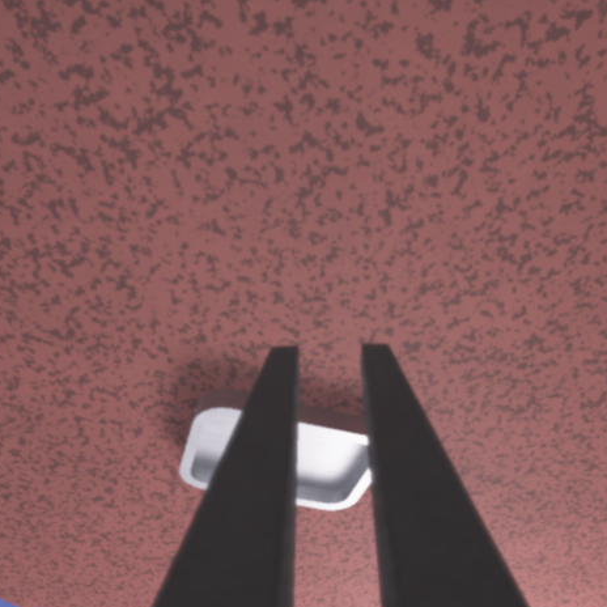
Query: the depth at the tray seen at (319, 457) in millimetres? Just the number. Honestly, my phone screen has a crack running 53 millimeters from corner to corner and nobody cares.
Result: 228
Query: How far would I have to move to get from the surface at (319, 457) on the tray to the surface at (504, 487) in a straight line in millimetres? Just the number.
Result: 109
